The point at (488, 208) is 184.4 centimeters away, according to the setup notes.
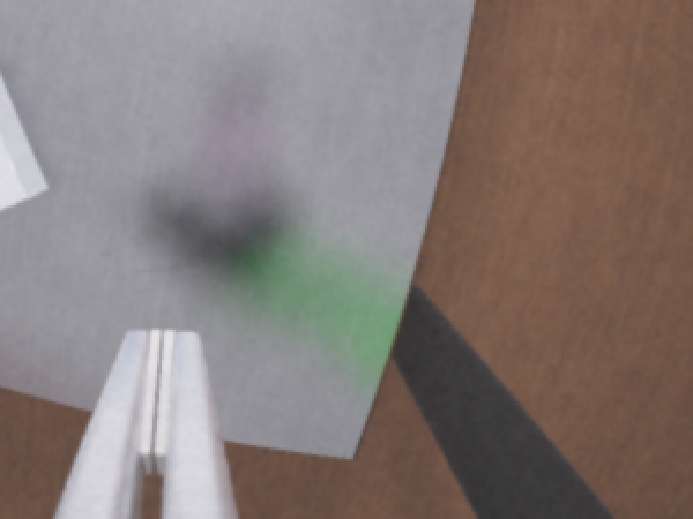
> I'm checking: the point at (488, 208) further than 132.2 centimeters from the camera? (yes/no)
yes
